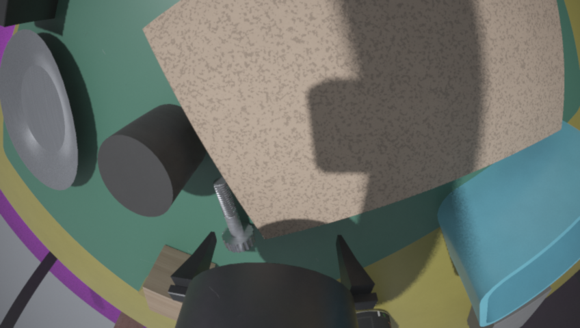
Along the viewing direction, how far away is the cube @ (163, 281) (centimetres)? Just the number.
17

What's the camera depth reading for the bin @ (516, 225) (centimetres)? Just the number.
9.7

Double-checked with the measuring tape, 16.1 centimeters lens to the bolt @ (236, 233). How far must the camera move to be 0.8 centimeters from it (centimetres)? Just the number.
15.3

